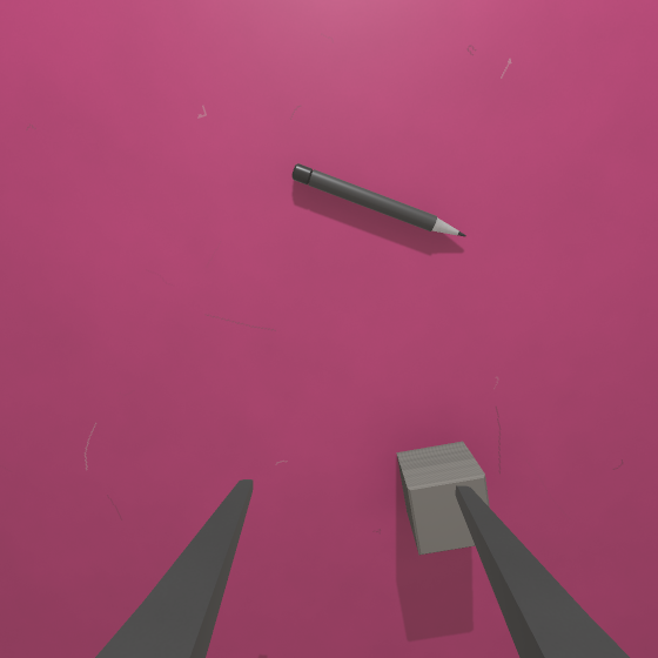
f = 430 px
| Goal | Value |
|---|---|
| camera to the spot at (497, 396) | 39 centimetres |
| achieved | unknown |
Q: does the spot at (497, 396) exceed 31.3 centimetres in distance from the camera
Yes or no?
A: no
